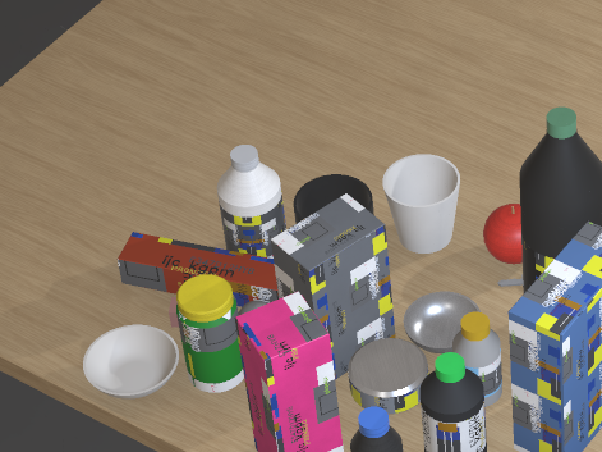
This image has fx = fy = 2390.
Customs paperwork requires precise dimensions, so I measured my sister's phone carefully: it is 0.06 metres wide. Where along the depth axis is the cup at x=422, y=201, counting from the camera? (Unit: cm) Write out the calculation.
Actual size: about 7.5 cm
Endpoints: (389, 203), (456, 203)
Size in pixels = 456 - 389 = 67 px
Depth = focal length * actual size / size in pixels = 2390 * 7.5 / 67 = 267.5 cm
